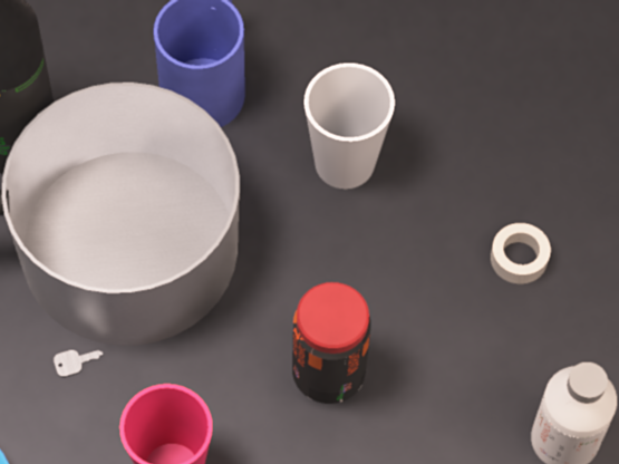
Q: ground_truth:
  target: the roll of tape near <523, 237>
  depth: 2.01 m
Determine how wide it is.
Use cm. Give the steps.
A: Depth ~ 201.0 cm (your figure)
Opposite edges: (491, 253), (549, 253)
Span in the image = 549 - 491 = 58 px
Focal length ~ 1940 px
Physical span = depth * span in the image / focal length = 201.0 * 58 / 1940 = 6.0 cm
